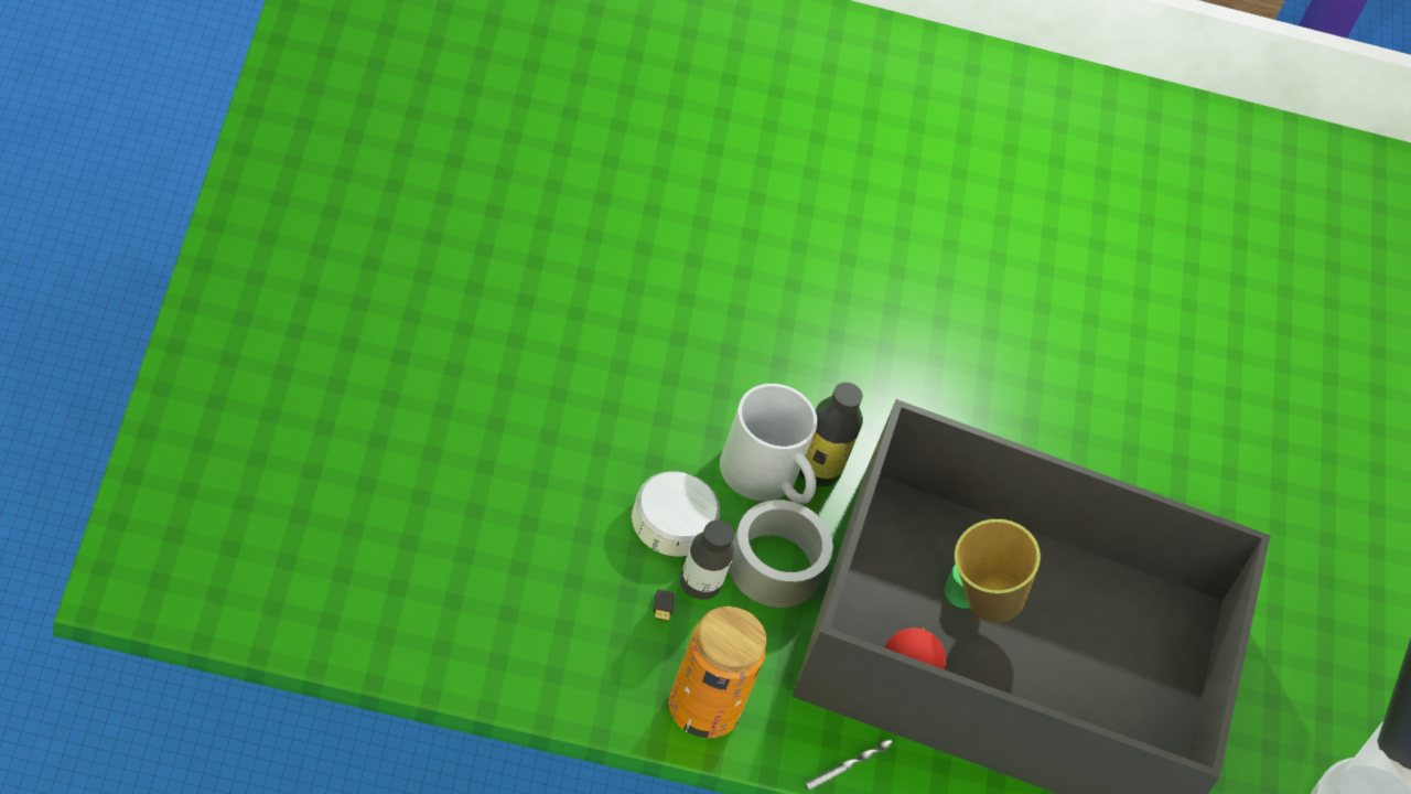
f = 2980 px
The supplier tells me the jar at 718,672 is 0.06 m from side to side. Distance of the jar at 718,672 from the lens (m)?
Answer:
2.41 m.
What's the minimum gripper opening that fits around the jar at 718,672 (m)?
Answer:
0.06 m wide.
